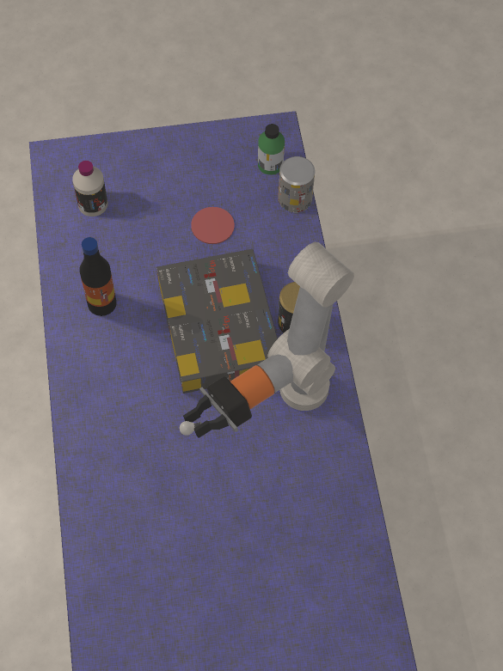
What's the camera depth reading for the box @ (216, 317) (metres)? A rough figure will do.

About 2.3 meters

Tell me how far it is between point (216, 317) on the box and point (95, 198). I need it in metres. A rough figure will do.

About 0.4 meters

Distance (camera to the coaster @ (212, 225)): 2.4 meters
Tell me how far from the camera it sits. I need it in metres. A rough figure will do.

2.4 meters

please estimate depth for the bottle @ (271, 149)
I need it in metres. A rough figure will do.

About 2.4 meters

